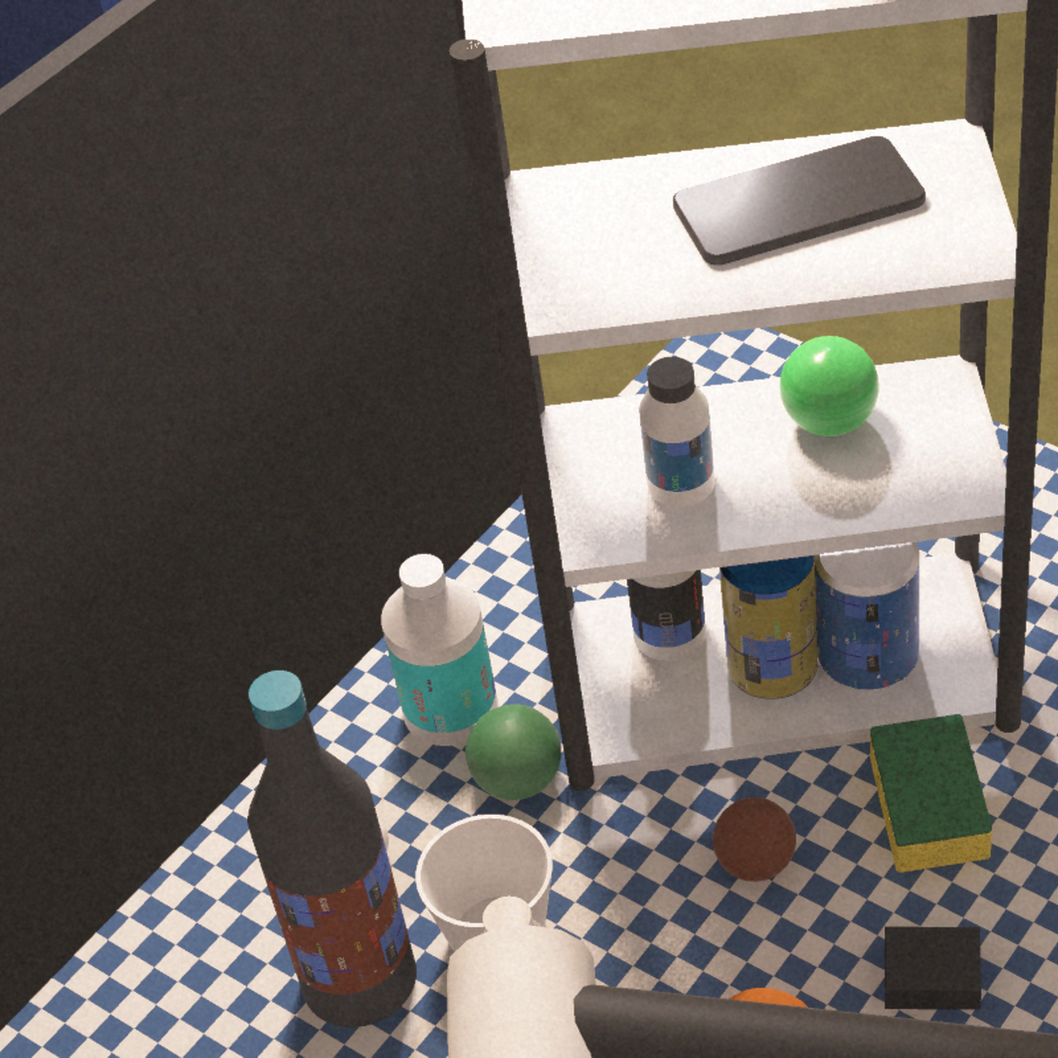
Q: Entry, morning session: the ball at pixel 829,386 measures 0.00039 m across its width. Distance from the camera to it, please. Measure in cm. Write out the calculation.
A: 0.00039 m can't be right, so I'll go by the picture.
Actual span ≈ 6.5 cm
Edge pixels: (785, 364), (873, 408)
Span in the image = √((873 - 785)² + (408 - 364)²) = 98 px
Focal length ≈ 2460 px
Depth = focal length × actual span / span in the image = 2460 × 6.5 / 98 = 163.2 cm
